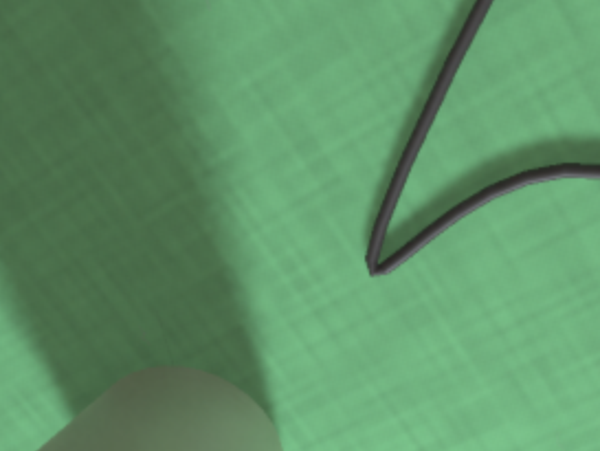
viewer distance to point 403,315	24.3 cm.
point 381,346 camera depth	24.7 cm.
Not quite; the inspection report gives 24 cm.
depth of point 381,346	24 cm.
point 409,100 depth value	21.6 cm.
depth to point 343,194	22.8 cm.
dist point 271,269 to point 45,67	6.6 cm.
